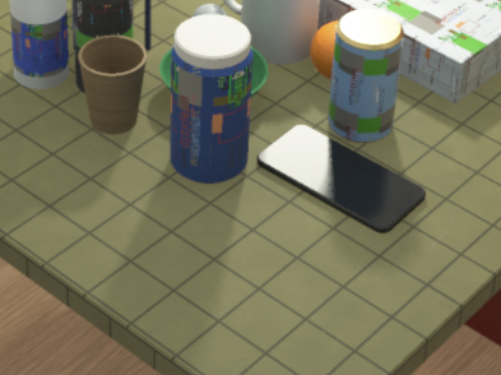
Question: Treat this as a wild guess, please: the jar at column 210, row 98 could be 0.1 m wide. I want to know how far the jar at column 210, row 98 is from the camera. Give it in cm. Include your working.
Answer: Actual size ≈ 7.3 cm
Edge pixels: (172, 98), (251, 99)
Size in pixels = √((251 - 172)² + (99 - 98)²) = 79 px
Focal length ≈ 1480 px
Depth = focal length × actual size / size in pixels = 1480 × 7.3 / 79 = 136.8 cm
